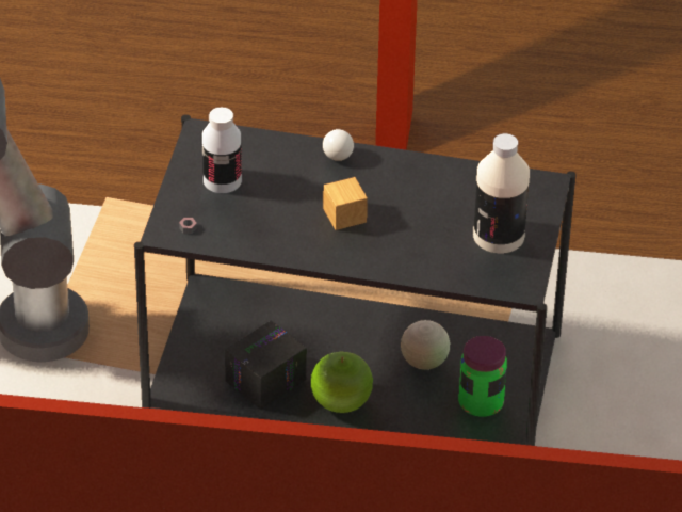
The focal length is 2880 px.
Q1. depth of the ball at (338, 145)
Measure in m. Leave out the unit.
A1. 3.76

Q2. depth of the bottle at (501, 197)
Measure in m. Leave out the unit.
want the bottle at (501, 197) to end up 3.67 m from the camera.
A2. 3.6

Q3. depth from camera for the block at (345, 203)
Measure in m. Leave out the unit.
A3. 3.67

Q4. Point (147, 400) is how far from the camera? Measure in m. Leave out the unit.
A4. 3.86

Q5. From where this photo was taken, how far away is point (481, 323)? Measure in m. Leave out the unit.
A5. 3.99

